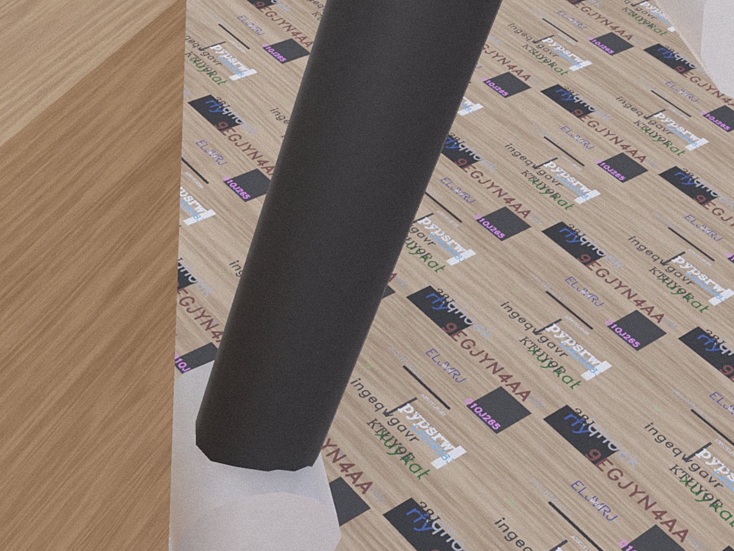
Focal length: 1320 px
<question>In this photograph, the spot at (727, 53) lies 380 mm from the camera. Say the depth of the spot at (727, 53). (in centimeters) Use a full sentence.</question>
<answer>The z-distance from the camera to the spot at (727, 53) is 38 centimetres.</answer>
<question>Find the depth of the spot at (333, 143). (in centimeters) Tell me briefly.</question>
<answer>The scene depth at the spot at (333, 143) is 47.2 centimetres.</answer>
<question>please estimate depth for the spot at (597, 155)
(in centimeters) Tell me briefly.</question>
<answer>The scene depth at the spot at (597, 155) is 105.8 centimetres.</answer>
